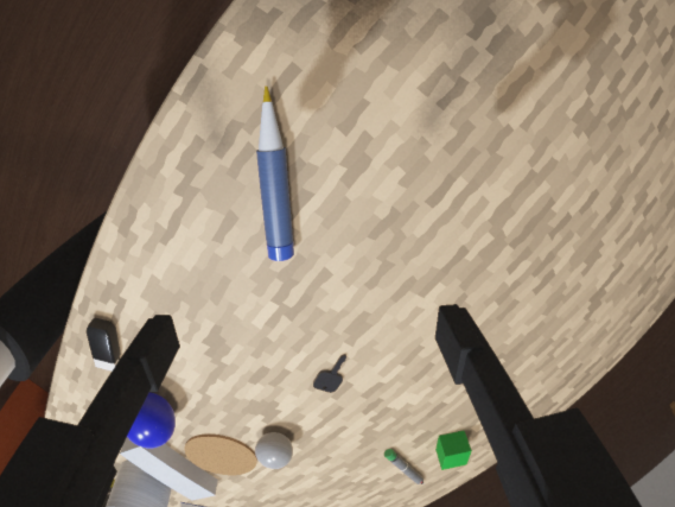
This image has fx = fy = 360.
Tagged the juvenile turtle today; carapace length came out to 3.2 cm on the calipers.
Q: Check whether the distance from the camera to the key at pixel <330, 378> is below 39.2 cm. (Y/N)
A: Y
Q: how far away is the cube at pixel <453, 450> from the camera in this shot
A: Roughly 34.9 cm
